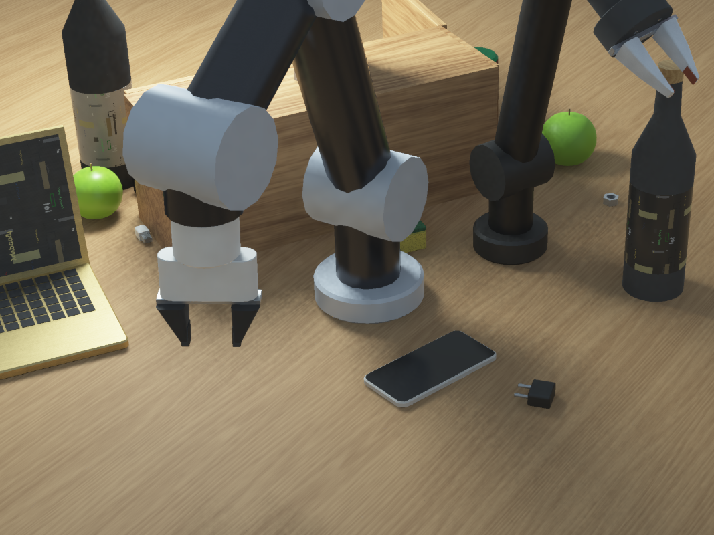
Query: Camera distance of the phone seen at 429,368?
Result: Approximately 1.69 m.
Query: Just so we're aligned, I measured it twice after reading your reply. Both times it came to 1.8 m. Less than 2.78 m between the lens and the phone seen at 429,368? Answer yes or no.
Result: Yes.
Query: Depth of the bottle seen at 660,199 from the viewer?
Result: Approximately 1.85 m.
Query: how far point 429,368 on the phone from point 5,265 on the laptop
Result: Approximately 0.62 m.
